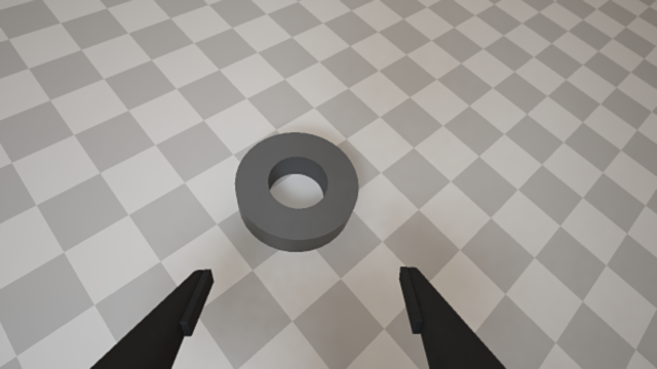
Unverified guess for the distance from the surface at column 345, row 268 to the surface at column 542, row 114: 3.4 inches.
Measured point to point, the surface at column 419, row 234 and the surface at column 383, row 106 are 3.8 inches apart.
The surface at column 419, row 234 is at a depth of 7.9 inches.
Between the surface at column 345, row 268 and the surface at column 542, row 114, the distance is 7.9 inches.
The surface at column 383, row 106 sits 9.7 inches from the camera.
